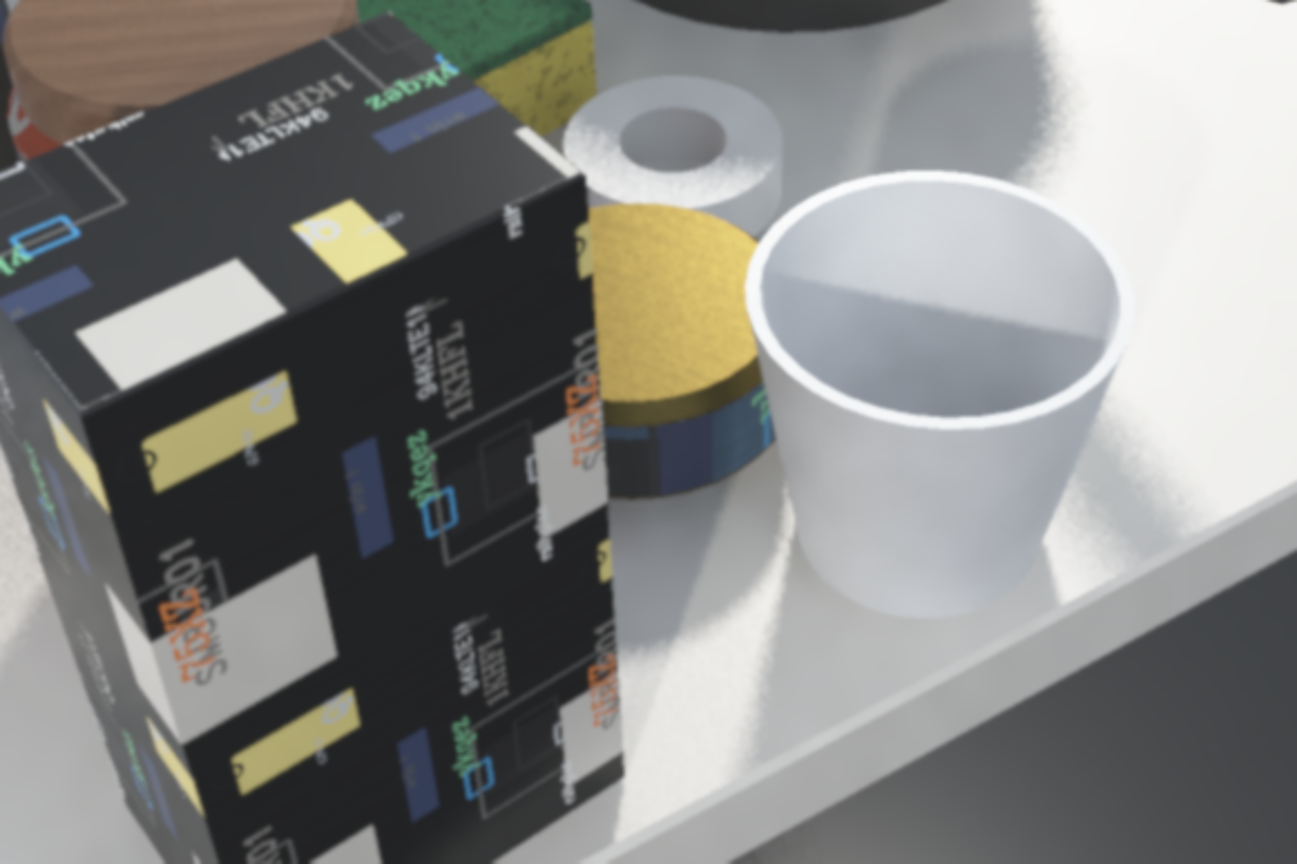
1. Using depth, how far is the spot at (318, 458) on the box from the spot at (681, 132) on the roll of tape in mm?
298 mm.
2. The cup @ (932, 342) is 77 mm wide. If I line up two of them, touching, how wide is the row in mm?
154 mm.
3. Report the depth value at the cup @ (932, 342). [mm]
490 mm.
